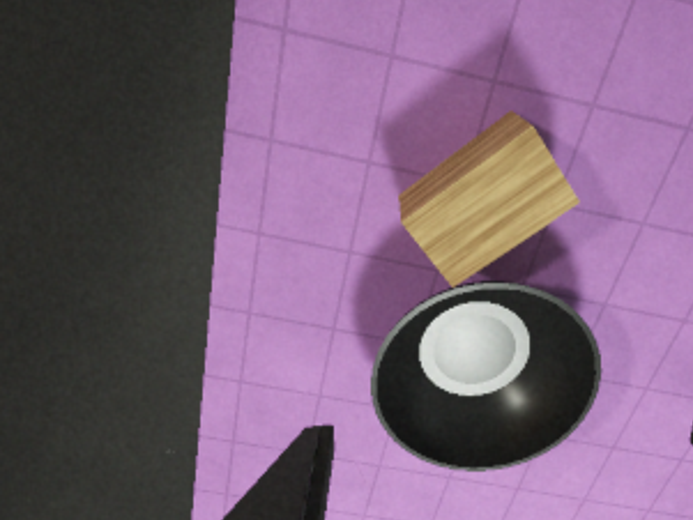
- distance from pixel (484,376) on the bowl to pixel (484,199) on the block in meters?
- about 0.129 meters
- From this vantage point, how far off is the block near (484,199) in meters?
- about 0.244 meters
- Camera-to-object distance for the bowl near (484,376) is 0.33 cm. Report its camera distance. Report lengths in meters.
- Roughly 0.325 meters. The 0.33 cm figure must have the wrong number or unit.
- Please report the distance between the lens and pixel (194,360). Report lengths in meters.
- about 0.337 meters
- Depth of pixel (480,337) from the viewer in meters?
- about 0.315 meters
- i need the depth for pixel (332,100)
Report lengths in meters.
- about 0.274 meters
